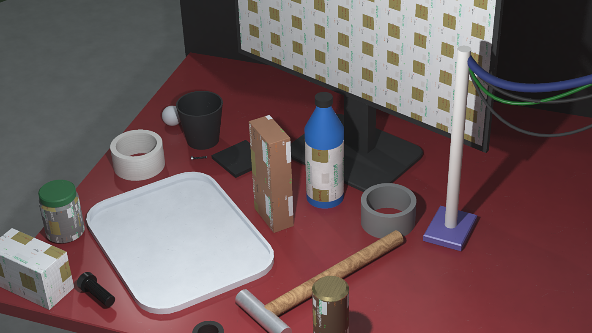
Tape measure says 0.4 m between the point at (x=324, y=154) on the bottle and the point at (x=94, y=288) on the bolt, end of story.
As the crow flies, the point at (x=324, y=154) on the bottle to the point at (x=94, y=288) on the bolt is 0.4 m.
